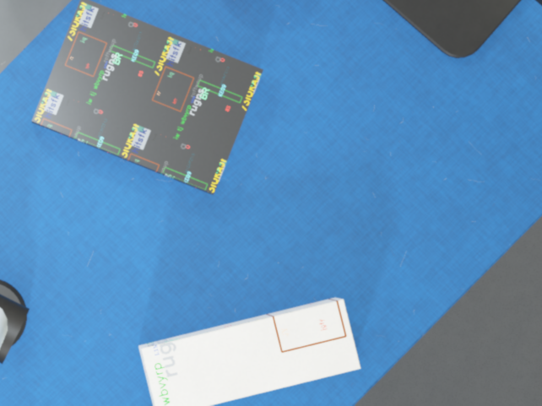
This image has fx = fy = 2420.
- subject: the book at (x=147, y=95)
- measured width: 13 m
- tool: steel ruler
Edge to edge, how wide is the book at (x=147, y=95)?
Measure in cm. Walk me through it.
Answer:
13 m can't be right, so I'll go by the picture.
Distance from the camera: about 242.2 cm
Edges: (122, 158), (172, 33)
Size in pixels = sqrt((172 - 122)^2 + (158 - 33)^2) = 135 px
Physical size = distance from the camera * size in pixels / focal length = 242.2 * 135 / 2420 = 13.5 cm
